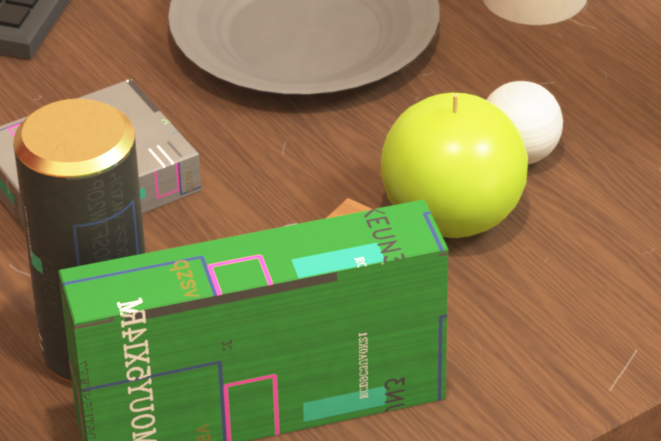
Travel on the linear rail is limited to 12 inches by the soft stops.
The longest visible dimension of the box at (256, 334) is 7 inches.
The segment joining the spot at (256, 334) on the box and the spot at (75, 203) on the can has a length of 4 inches.
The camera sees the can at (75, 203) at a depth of 42 inches.
